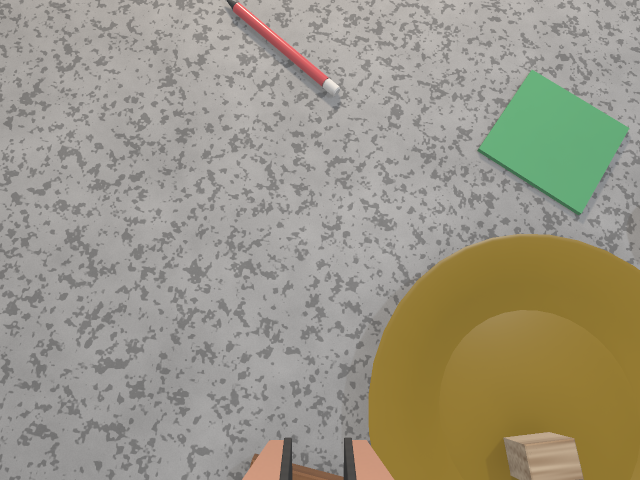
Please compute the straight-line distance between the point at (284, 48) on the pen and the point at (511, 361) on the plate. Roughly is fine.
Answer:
11 in
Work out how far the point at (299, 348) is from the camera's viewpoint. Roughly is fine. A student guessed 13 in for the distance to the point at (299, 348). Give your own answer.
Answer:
12 in
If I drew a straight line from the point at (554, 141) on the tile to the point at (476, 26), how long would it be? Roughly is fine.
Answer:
5 in
